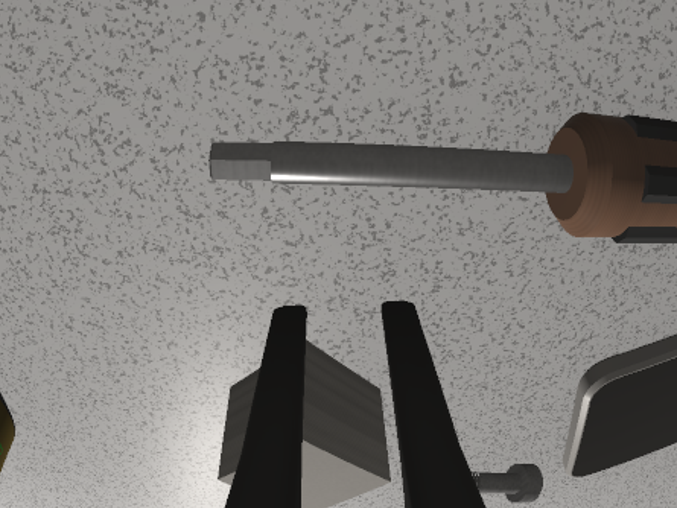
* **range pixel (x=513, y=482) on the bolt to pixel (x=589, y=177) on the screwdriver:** 131 millimetres
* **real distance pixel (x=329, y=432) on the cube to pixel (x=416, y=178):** 61 millimetres
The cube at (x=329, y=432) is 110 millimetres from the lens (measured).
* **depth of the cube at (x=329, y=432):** 110 millimetres
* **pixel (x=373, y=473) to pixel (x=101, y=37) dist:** 112 millimetres
